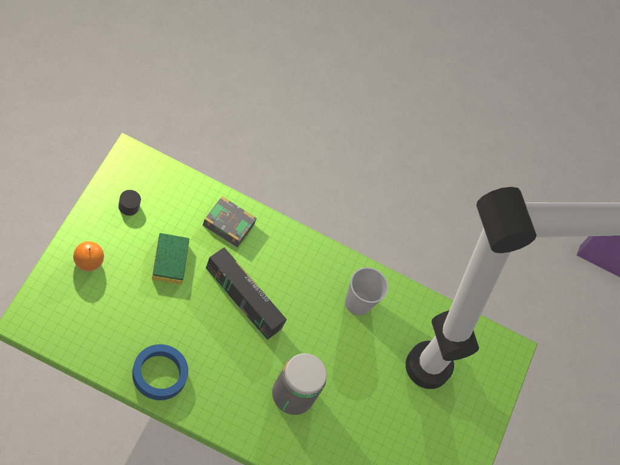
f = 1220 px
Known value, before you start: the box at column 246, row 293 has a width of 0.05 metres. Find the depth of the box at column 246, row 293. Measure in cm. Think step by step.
Real span ≈ 5.0 cm (from the question)
Endpoints: (234, 302), (256, 284)
Apparent span = √((256 − 234)² + (302 − 284)²) = 28 px
Depth = focal length × real span ÷ apparent span = 1220 × 5.0 ÷ 28 = 217.9 cm
